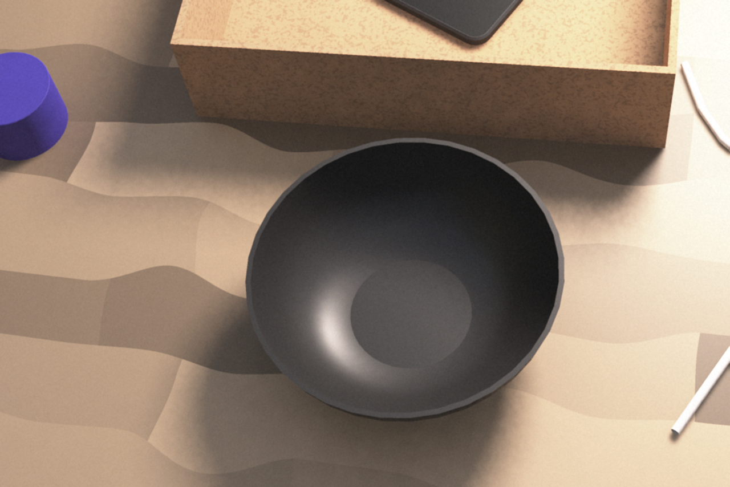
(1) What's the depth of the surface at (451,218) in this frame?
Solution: 79.9 cm
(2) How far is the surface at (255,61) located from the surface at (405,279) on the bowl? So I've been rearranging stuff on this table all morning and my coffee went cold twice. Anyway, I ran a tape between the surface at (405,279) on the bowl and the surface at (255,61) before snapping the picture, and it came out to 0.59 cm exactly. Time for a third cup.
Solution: About 16.1 cm, going by the photo. Is 0.59 cm a typo?
